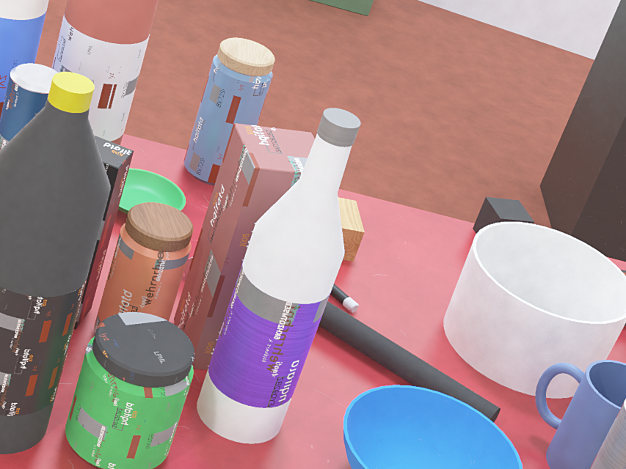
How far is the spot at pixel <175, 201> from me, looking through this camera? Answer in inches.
61.1 inches.
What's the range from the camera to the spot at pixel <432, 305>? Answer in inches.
61.1 inches.
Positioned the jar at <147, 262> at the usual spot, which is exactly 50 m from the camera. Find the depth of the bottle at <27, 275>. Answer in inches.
42.8 inches.
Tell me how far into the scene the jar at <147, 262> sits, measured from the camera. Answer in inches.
I think there's been a mix-up: it looks like 50.1 inches, not 50 m.
